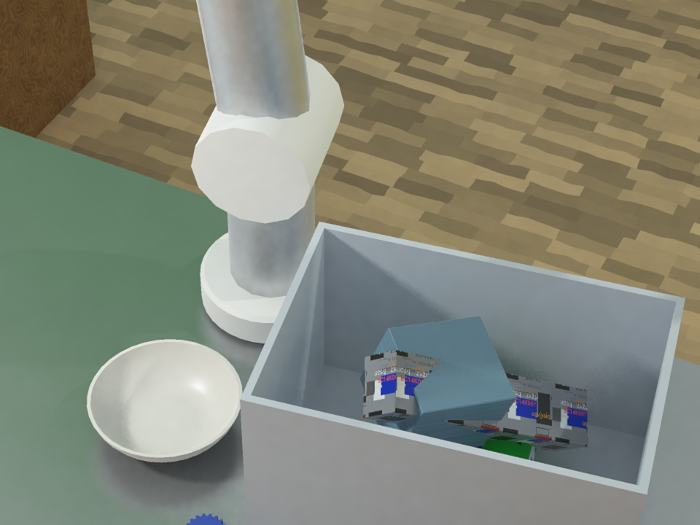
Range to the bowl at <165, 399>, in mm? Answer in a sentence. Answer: The range from the camera to the bowl at <165, 399> is 1386 mm.
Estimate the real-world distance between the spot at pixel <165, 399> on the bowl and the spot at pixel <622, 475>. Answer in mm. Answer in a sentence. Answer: The segment joining the spot at pixel <165, 399> on the bowl and the spot at pixel <622, 475> has a length of 397 mm.
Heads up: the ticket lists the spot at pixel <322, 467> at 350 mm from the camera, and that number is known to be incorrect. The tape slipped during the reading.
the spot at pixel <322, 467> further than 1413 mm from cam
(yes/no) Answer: No
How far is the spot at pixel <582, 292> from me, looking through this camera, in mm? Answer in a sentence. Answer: The depth of the spot at pixel <582, 292> is 1269 mm.
